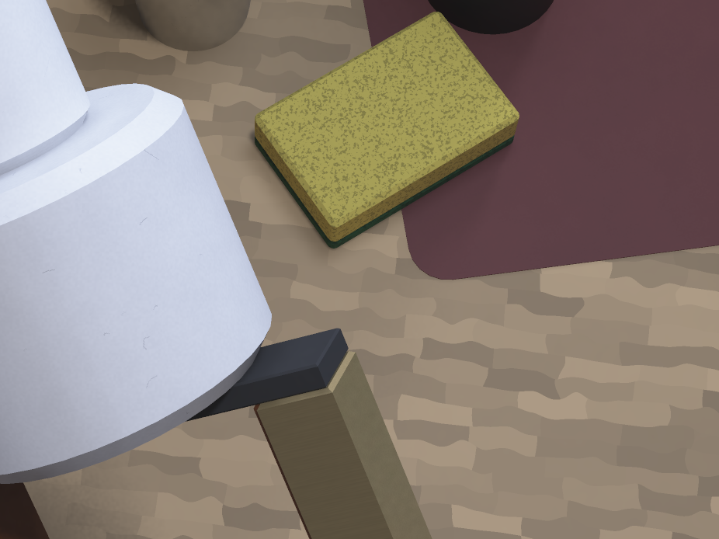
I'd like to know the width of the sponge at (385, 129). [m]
0.063 m
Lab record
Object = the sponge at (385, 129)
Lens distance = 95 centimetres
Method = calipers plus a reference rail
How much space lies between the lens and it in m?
0.95 m
